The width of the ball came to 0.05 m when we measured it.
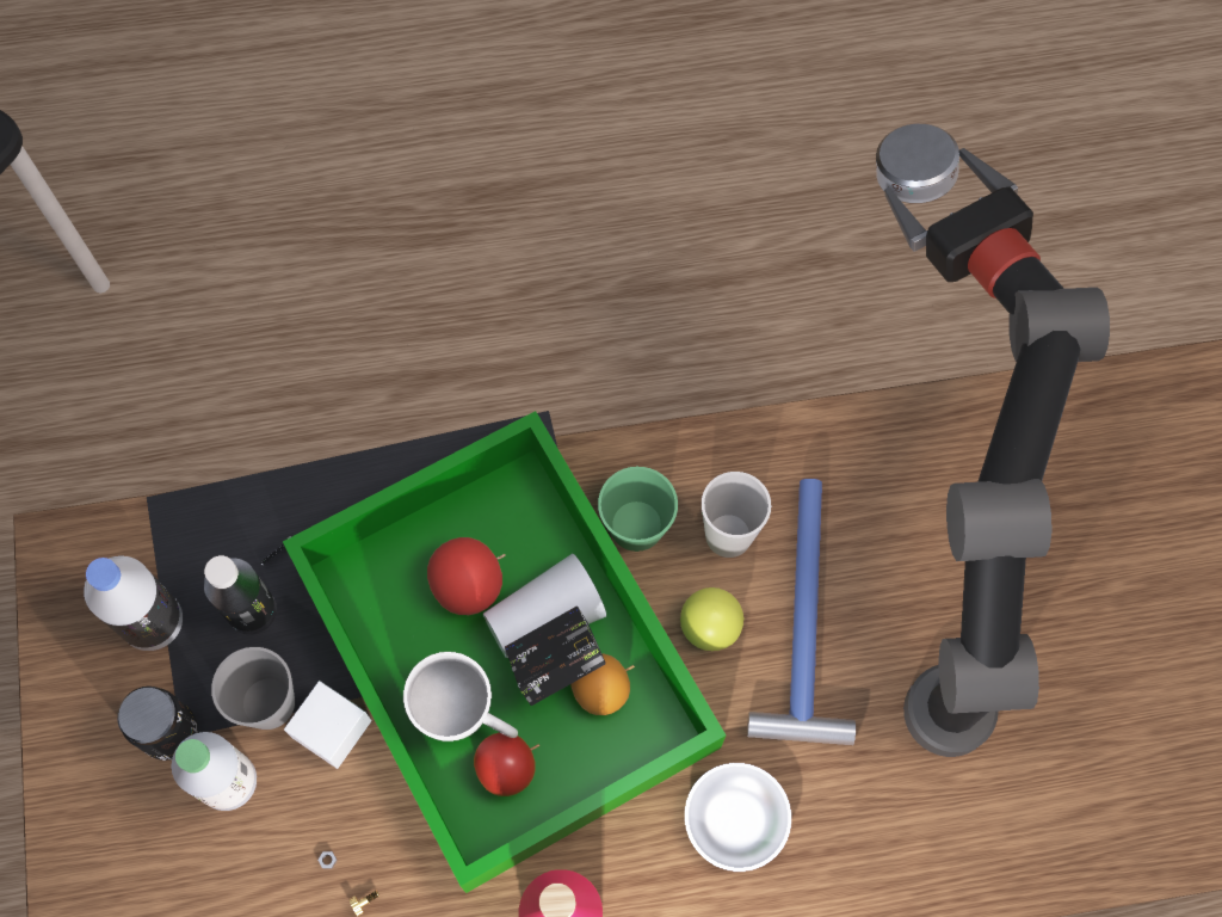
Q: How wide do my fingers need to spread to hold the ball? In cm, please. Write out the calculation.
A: Physical size = 5.0 cm (your figure)
Answer: 5.0 cm
